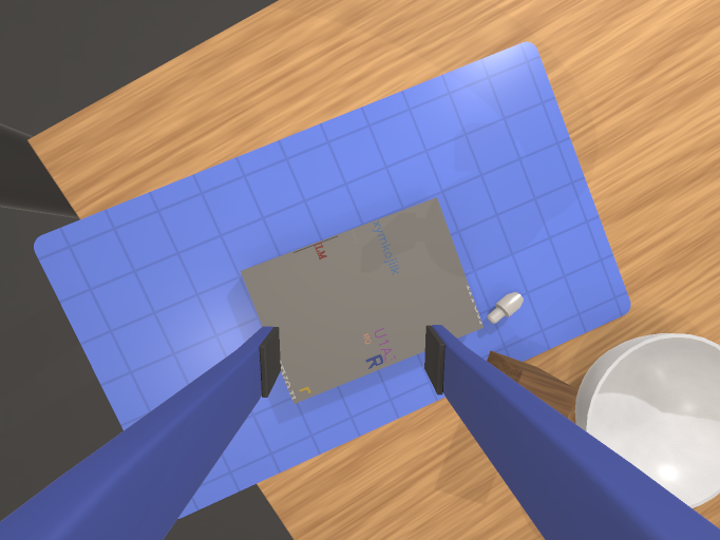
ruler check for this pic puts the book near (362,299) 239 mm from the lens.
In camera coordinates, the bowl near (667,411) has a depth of 272 mm.
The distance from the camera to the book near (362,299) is 239 mm.
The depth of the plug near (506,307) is 249 mm.
